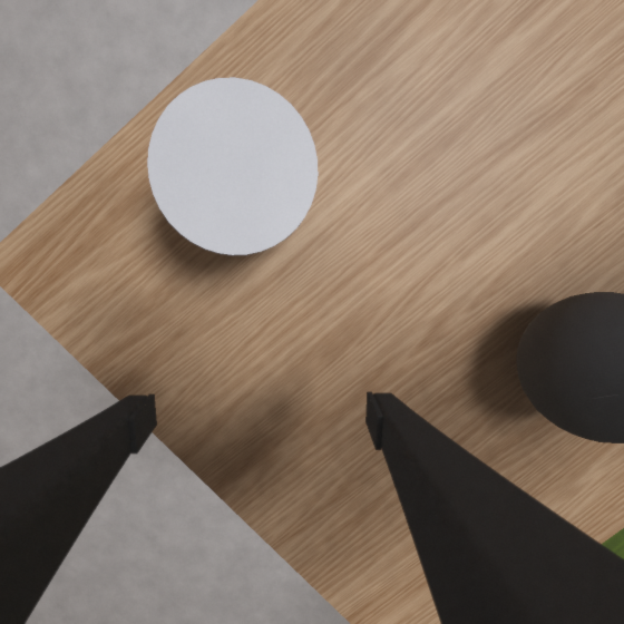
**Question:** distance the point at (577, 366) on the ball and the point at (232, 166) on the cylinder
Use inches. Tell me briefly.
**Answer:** I get 5.9 inches.

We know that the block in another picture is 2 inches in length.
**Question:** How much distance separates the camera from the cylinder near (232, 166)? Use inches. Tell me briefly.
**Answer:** 4.9 inches from the camera.

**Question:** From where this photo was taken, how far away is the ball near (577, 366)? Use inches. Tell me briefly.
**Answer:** Close to 6 inches.

